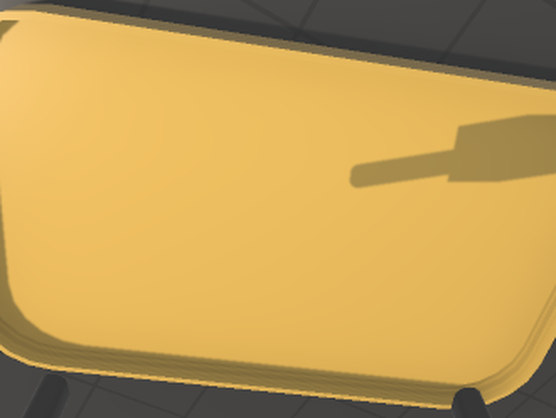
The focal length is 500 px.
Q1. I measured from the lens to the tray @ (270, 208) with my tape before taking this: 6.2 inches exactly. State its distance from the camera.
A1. 6.2 inches.

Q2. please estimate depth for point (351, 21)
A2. 5.2 inches.

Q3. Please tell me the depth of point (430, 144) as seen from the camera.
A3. 5.8 inches.

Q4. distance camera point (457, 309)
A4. 7.1 inches.

